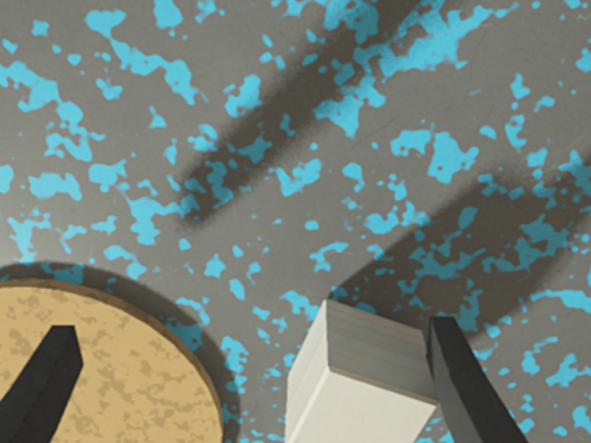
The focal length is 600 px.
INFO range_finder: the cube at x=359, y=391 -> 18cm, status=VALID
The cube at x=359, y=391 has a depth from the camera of 18cm.
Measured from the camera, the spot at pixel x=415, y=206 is 19.2cm away.
